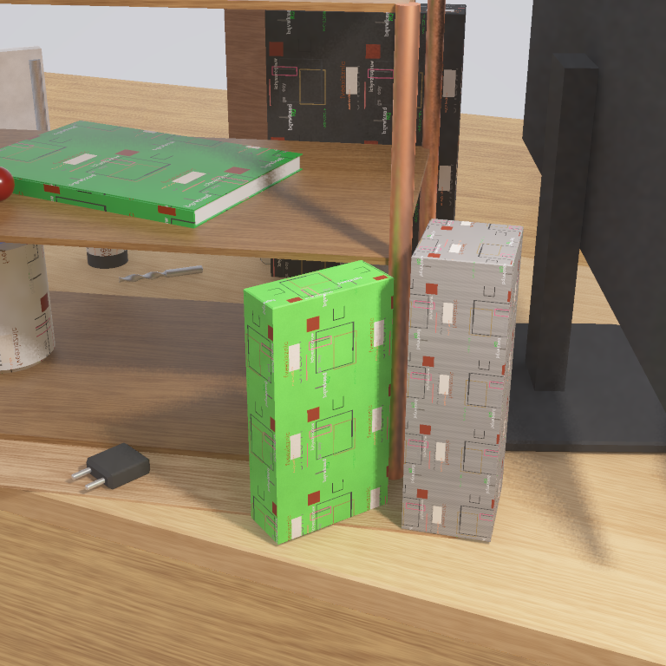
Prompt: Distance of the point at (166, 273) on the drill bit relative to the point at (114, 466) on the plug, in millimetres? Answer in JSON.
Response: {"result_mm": 400}

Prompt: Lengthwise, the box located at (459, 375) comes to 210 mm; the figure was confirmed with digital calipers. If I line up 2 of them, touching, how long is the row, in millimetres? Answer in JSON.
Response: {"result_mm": 420}

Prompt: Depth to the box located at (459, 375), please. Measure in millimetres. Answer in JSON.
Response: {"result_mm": 688}

